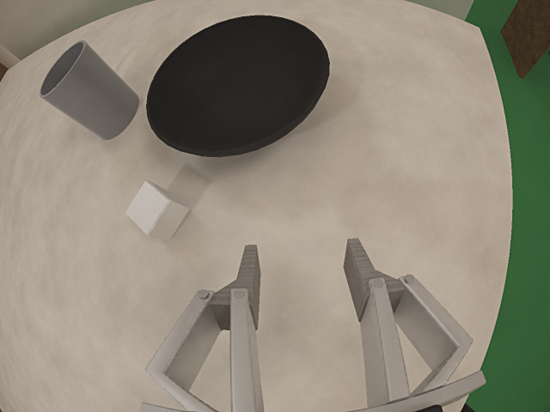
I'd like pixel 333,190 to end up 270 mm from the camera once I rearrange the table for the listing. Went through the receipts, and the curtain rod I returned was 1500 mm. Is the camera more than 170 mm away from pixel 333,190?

Yep

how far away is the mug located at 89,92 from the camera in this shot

192 mm or so.

